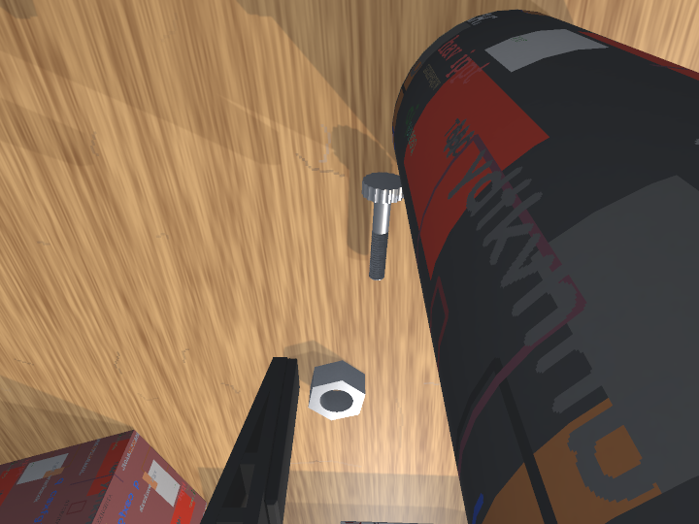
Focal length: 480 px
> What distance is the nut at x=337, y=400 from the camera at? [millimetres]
183mm.
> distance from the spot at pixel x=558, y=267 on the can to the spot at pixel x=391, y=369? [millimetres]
147mm.
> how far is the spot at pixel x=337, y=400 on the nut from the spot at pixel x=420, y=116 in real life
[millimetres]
124mm.
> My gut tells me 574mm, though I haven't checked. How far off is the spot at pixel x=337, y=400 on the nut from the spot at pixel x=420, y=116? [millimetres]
124mm.
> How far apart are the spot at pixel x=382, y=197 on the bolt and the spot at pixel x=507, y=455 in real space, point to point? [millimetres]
97mm.
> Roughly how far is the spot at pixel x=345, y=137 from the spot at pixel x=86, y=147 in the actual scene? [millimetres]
72mm.
